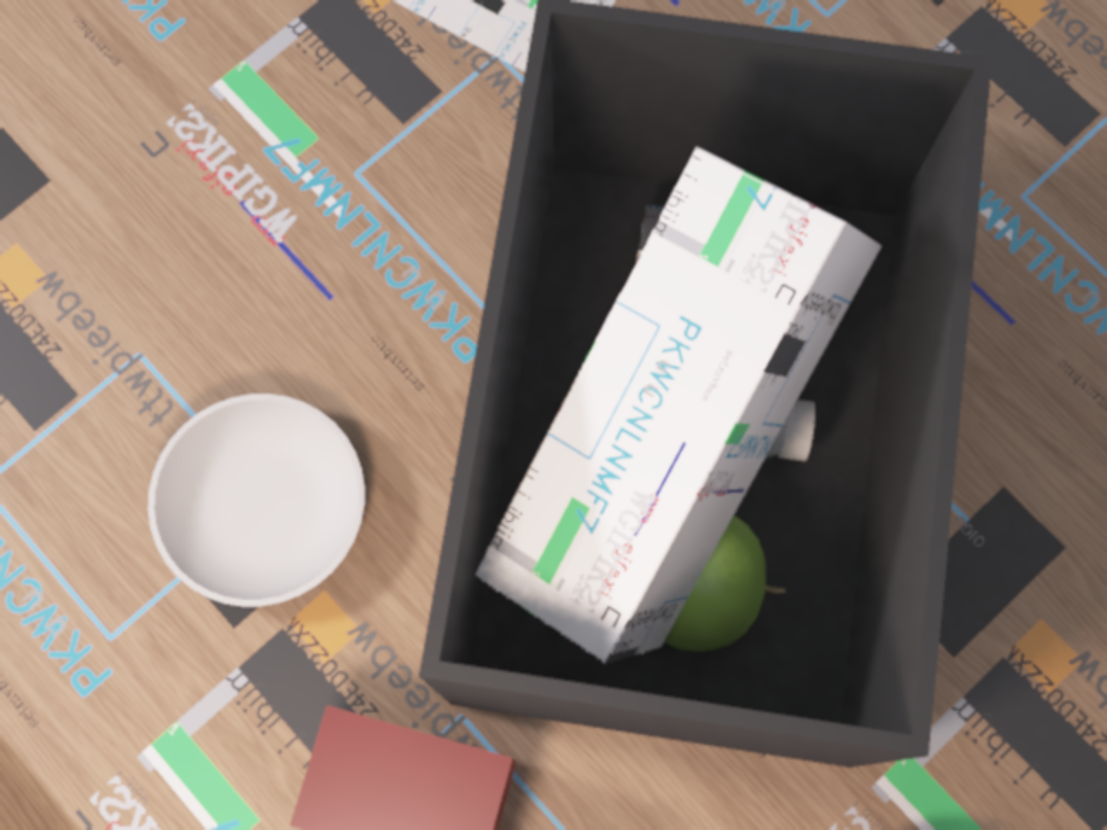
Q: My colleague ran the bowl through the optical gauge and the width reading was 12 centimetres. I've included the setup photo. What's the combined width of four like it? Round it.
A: 48 centimetres
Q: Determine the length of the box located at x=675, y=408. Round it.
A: 23 centimetres
